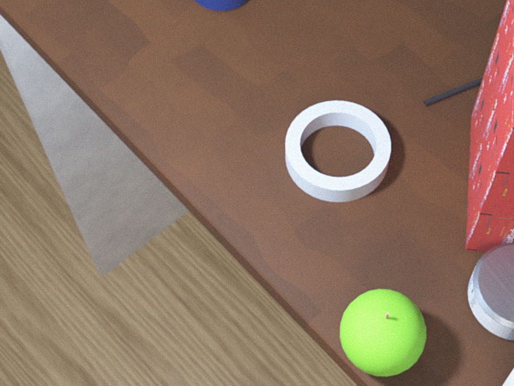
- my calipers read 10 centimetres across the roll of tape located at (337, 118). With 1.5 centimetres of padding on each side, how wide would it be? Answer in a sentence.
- That would be 13 centimetres.
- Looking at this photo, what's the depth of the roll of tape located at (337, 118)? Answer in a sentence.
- The range from the camera to the roll of tape located at (337, 118) is 90.3 centimetres.
